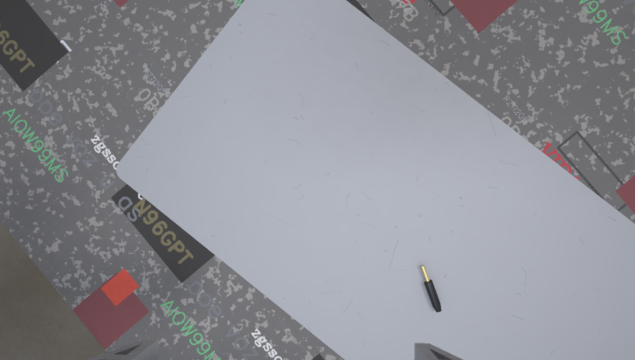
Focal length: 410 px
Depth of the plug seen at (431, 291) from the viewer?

42.9cm

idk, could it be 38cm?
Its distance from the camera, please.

42.9cm

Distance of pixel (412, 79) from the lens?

43.5cm

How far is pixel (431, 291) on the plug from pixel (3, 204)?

47.6cm

